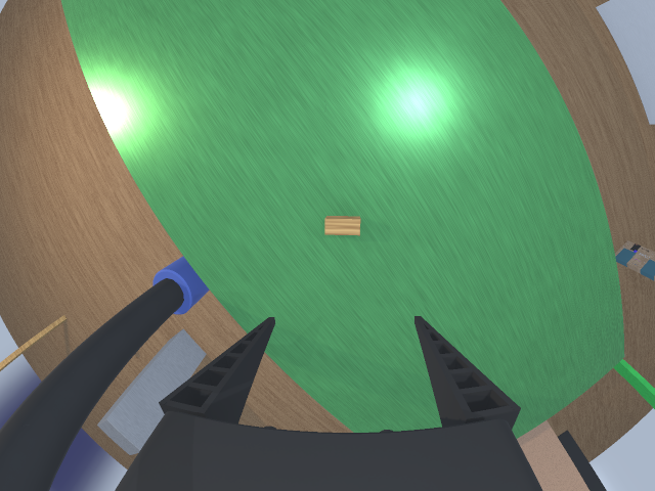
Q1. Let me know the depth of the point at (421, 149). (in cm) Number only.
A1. 38.4

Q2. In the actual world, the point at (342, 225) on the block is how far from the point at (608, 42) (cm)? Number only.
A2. 202.7

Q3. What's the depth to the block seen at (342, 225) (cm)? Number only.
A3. 40.2

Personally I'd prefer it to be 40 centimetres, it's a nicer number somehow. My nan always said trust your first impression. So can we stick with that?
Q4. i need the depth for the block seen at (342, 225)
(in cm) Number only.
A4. 40.2

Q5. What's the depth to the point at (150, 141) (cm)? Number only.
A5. 41.6

